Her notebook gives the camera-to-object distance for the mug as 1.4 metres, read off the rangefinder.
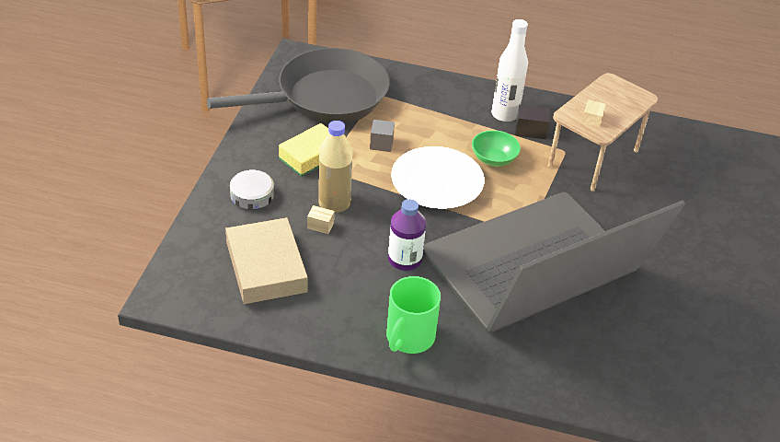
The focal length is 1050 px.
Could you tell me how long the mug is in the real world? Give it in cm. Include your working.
Distance from the camera ≈ 140.0 cm (your figure)
Endpoints: (408, 353), (417, 276)
Size in pixels = √((417 − 408)² + (353 − 276)²) = 78 px
Actual size = distance from the camera × size in pixels ÷ focal length = 140.0 × 78 ÷ 1050 = 10.4 cm
